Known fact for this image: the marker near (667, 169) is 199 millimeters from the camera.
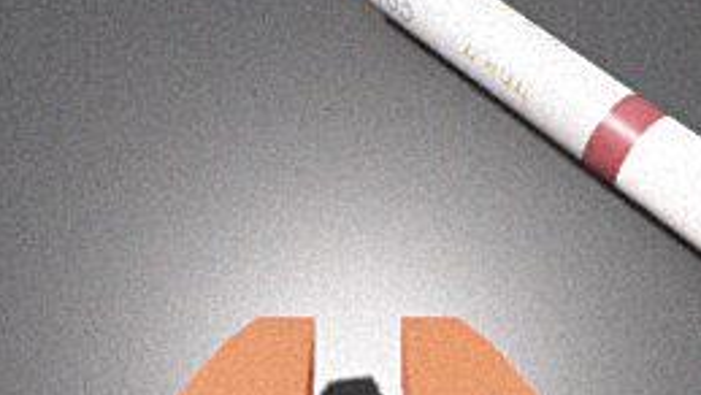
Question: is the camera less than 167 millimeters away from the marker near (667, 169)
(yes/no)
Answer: No.

